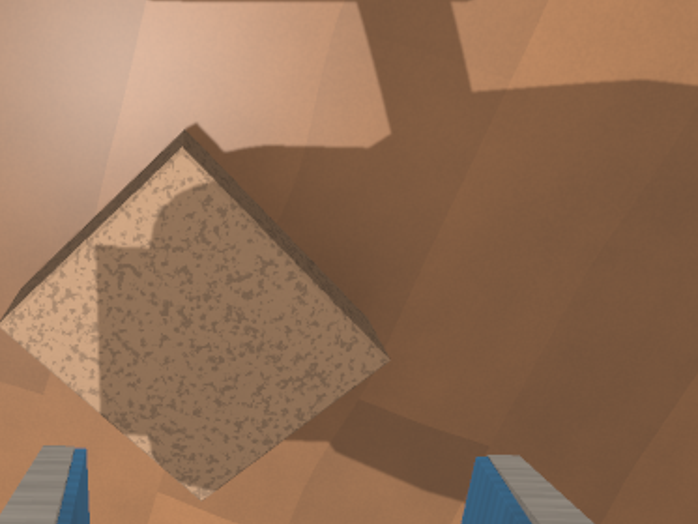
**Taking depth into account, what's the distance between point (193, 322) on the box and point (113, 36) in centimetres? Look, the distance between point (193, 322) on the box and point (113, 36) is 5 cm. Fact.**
Taking depth into account, point (193, 322) on the box and point (113, 36) are 5 cm apart.

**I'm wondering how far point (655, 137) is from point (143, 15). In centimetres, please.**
Measured point to point, point (143, 15) and point (655, 137) are 9 cm apart.

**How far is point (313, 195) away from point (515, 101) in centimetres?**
Straight-line distance, point (313, 195) to point (515, 101): 3.7 cm.

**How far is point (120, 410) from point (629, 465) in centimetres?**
Measured point to point, point (120, 410) and point (629, 465) are 10.7 cm apart.

